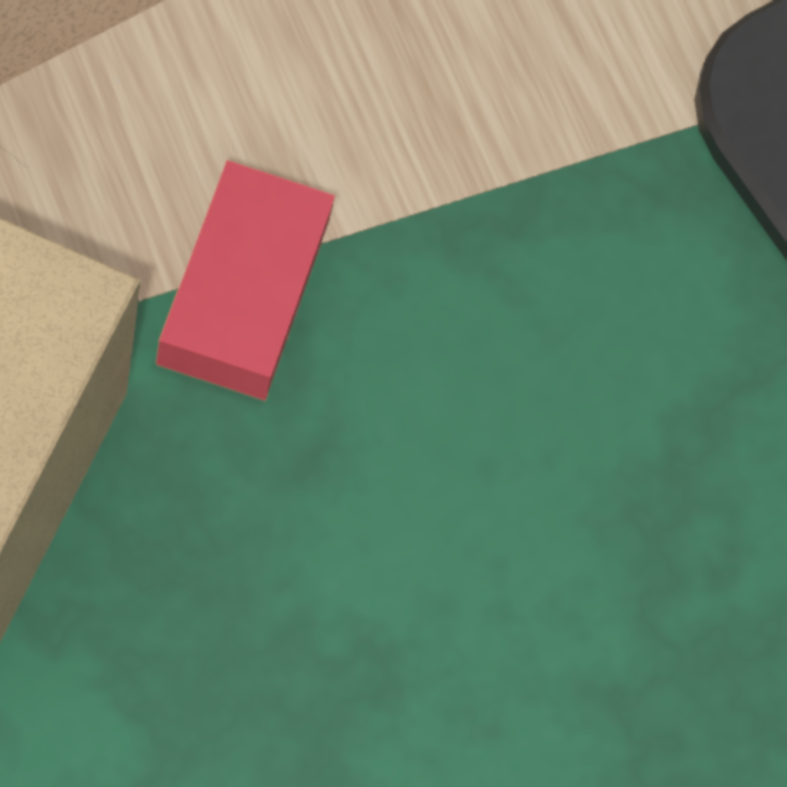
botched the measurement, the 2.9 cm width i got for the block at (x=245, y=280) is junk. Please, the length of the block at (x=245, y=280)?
roughly 5 cm
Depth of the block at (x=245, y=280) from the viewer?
roughly 81.7 cm
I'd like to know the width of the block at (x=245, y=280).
roughly 2.6 cm
